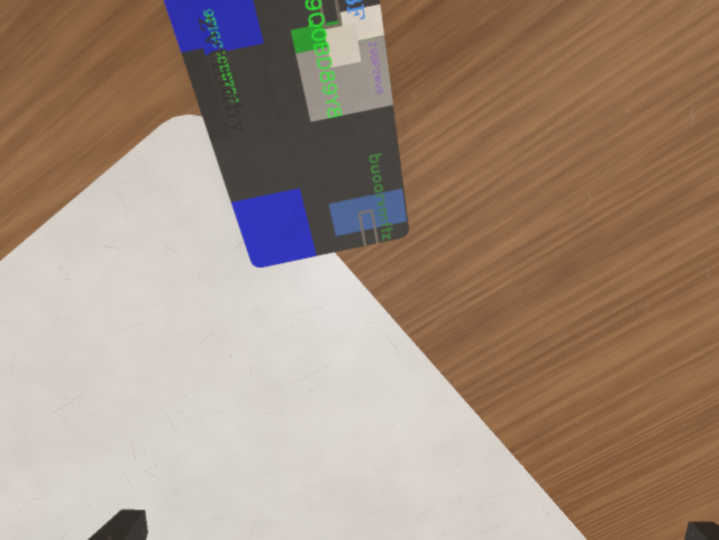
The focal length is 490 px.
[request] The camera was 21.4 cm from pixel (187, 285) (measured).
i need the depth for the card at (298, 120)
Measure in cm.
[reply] 18.4 cm
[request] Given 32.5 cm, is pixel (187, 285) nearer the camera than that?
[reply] yes
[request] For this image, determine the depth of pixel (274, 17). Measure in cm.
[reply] 16.6 cm
